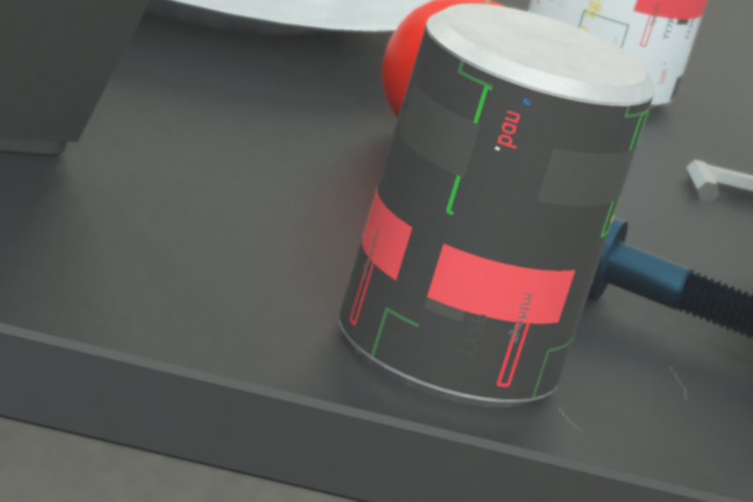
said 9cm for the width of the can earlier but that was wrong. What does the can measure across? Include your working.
Depth ≈ 81.1 cm
Opposite edges: (382, 171), (604, 243)
Size in pixels = √((604 − 382)² + (243 − 171)²) = 233 px
Focal length ≈ 2610 px
Actual size = depth × size in pixels / focal length = 81.1 × 233 / 2610 = 7.2 cm
